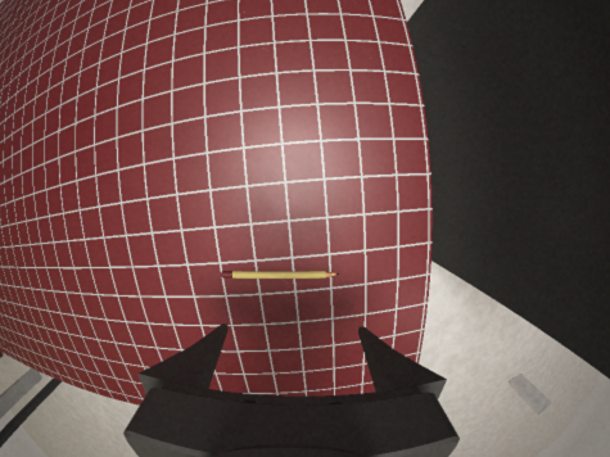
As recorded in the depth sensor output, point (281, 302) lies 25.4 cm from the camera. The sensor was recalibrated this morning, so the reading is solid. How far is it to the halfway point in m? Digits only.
0.127
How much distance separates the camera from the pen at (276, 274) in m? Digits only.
0.242
